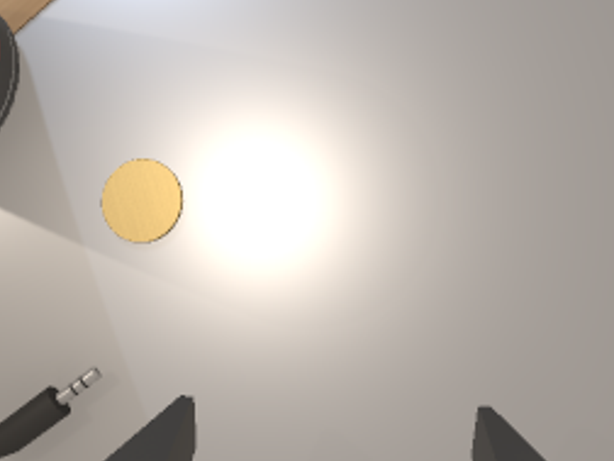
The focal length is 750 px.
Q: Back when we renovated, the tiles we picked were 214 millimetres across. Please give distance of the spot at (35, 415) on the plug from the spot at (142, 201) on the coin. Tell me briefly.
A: Just about 64 millimetres.
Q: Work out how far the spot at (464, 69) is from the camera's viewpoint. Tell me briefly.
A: About 194 millimetres from the camera.
